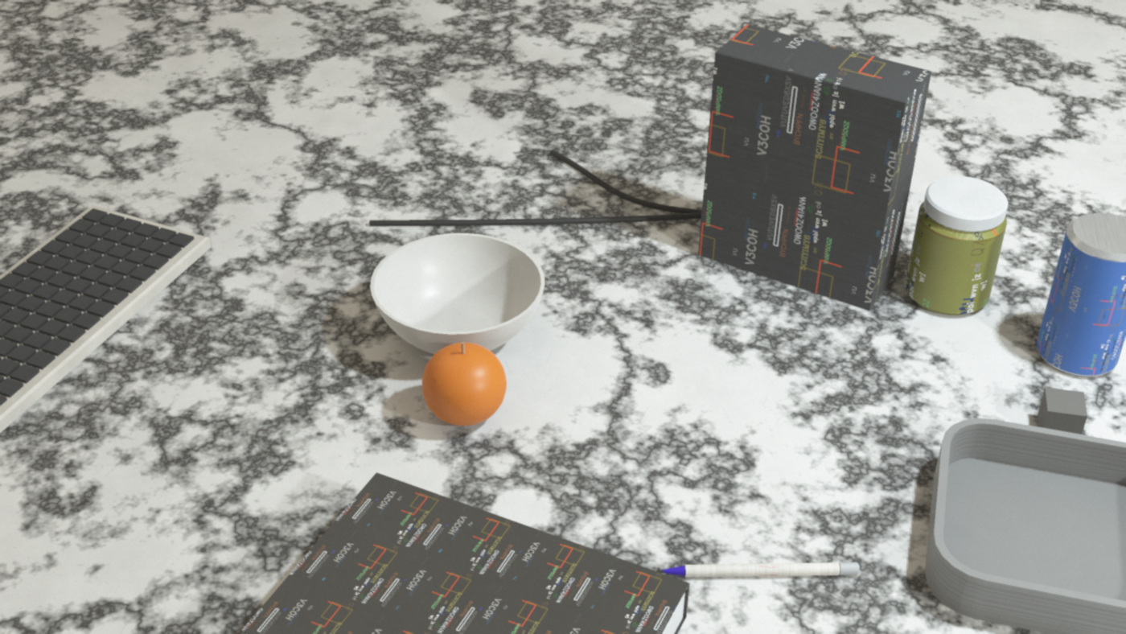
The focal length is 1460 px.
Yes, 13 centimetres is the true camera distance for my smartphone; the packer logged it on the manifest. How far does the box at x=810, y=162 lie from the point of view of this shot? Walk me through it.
Physical size: about 17.3 cm
Edges: (707, 148), (910, 186)
Size in the image = sqrt((910 - 707)^2 + (186 - 148)^2) = 207 px
Depth = focal length * physical size / size in the image = 1460 * 17.3 / 207 = 122.0 cm
